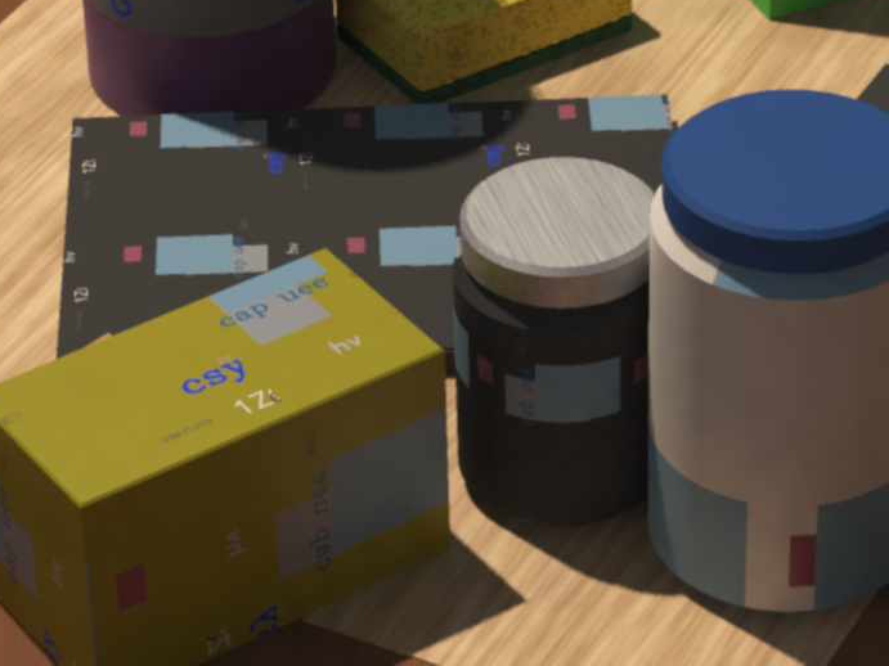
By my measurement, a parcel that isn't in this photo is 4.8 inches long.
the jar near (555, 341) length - 4.3 inches.
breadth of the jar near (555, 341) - 2.3 inches.
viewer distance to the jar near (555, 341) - 47.2 inches.
